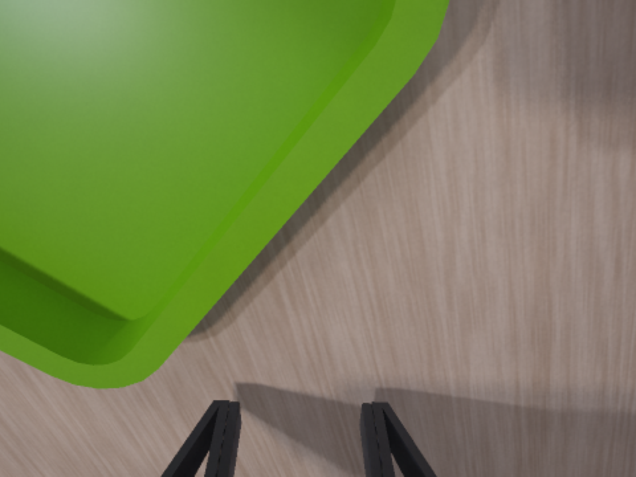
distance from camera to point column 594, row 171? 0.073 m
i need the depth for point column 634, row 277 0.083 m
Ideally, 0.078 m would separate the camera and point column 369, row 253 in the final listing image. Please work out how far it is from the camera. 0.081 m
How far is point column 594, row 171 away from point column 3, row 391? 0.129 m
